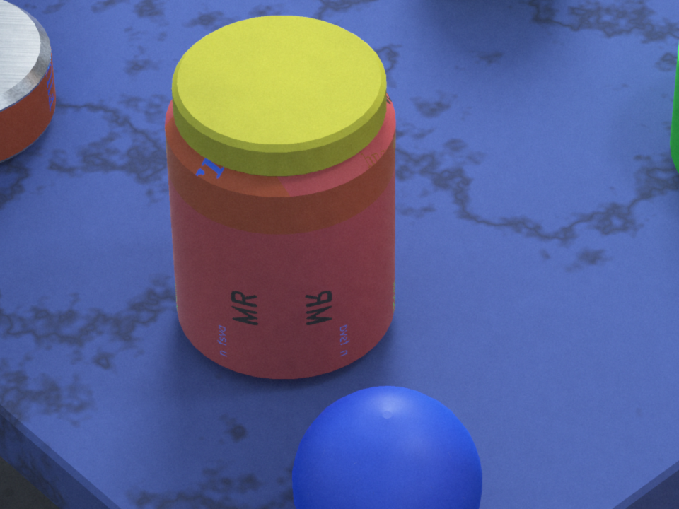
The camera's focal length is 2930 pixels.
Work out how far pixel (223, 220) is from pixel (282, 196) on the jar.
2.7 centimetres
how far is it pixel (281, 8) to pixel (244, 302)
23.6 centimetres
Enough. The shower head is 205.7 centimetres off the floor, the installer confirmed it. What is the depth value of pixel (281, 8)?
127.9 centimetres
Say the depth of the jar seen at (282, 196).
104.1 centimetres
